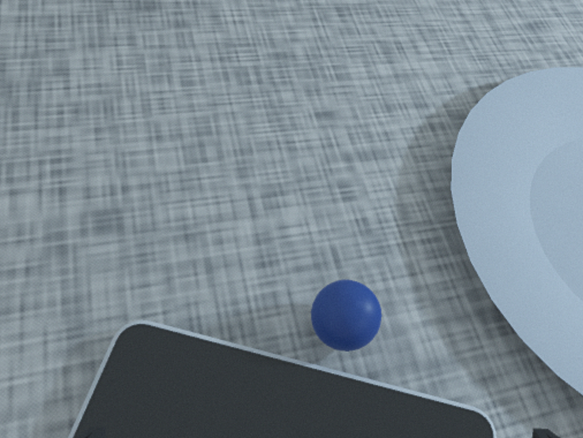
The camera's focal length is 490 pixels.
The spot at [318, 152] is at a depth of 253 mm.
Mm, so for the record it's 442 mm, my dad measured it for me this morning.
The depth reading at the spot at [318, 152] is 442 mm.
